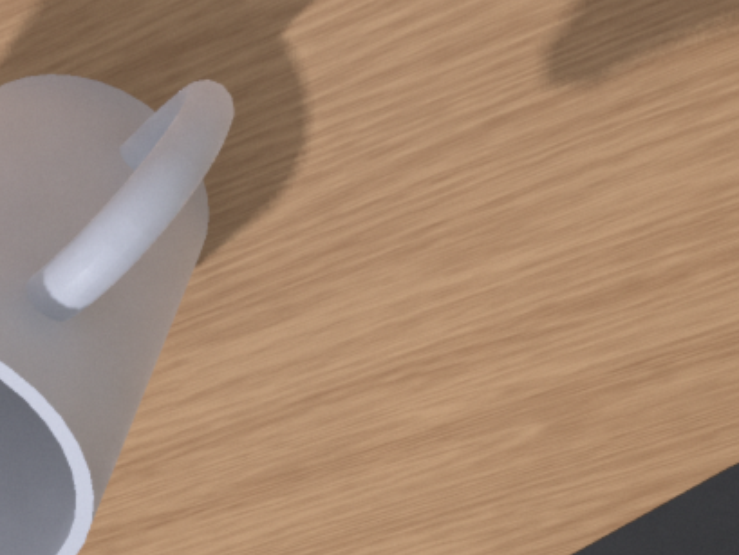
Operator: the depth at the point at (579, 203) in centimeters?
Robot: about 24.6 cm
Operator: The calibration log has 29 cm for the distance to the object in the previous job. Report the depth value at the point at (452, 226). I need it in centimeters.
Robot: about 25.1 cm
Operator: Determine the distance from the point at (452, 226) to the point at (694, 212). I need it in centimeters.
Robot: about 6.7 cm
